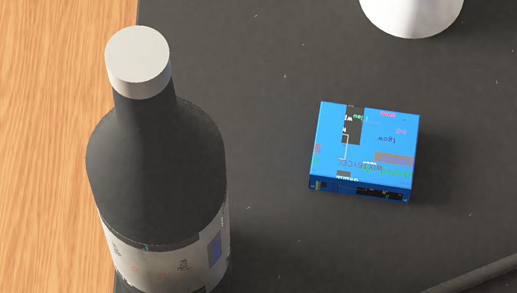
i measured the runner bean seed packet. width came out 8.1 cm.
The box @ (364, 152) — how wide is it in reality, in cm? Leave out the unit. 6.8
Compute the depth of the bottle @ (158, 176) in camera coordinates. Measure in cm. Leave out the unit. 65.5
